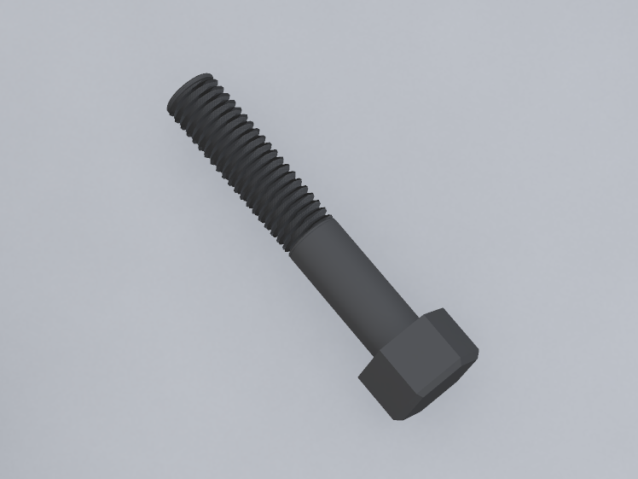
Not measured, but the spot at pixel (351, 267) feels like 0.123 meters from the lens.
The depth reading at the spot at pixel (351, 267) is 0.289 meters.
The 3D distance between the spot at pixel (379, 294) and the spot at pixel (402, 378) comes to 0.015 meters.
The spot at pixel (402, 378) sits 0.281 meters from the camera.
